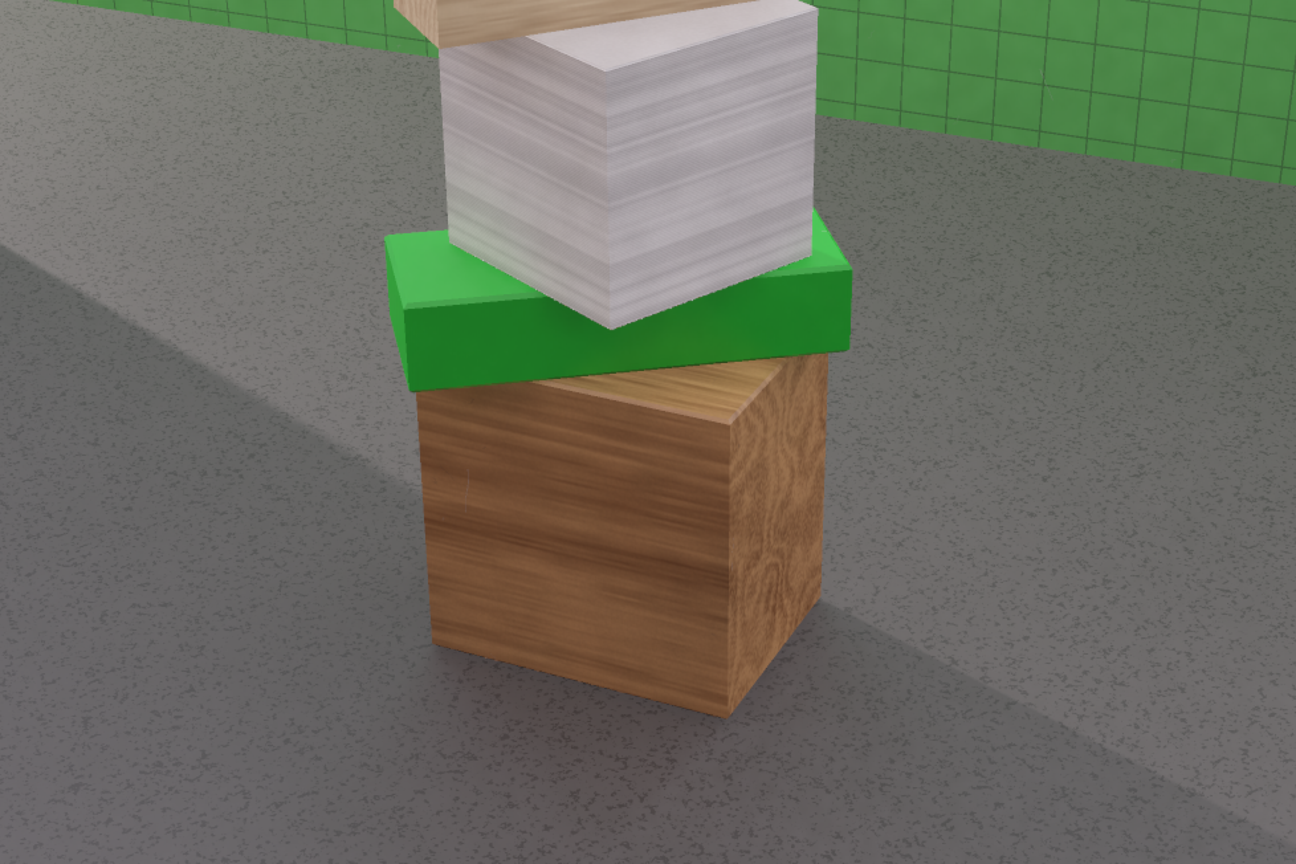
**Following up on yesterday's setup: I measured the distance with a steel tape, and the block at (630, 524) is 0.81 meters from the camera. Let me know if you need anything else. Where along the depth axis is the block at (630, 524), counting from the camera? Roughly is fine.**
The range from the camera to the block at (630, 524) is 0.81 meters.

